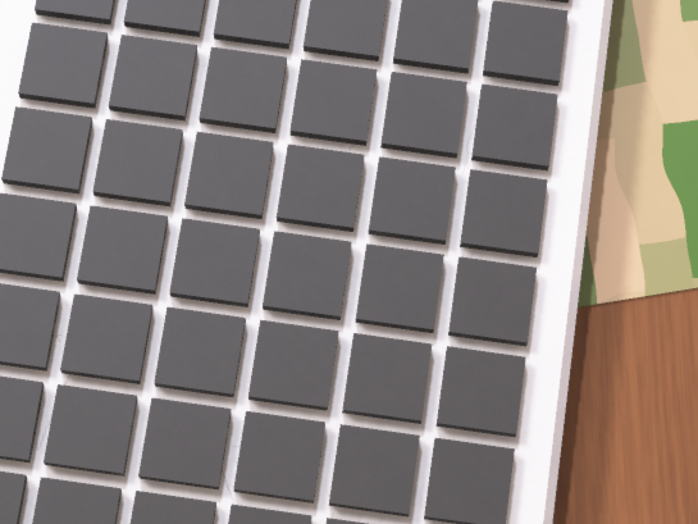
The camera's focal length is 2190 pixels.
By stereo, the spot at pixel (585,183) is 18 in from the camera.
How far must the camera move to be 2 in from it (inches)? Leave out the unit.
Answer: 16
